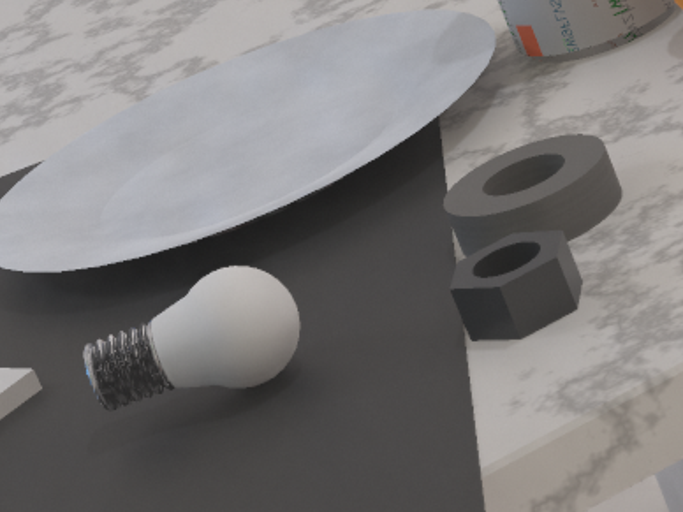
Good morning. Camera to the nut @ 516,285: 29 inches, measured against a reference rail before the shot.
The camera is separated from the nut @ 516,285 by 29 inches.
